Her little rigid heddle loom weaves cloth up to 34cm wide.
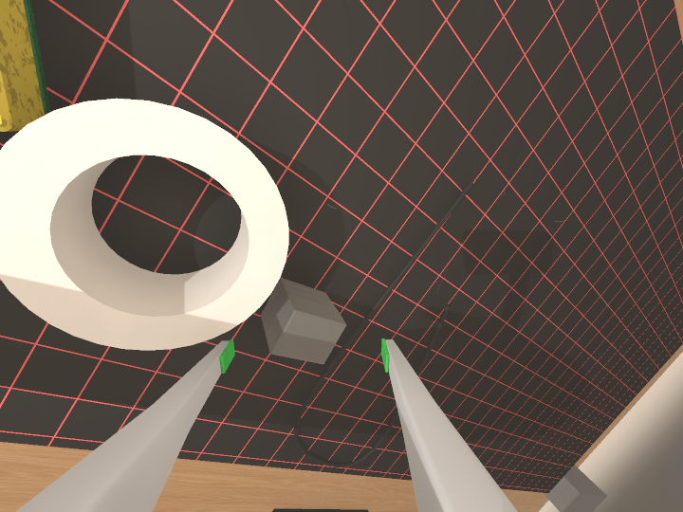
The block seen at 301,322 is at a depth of 18cm.
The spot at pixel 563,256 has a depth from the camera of 33cm.
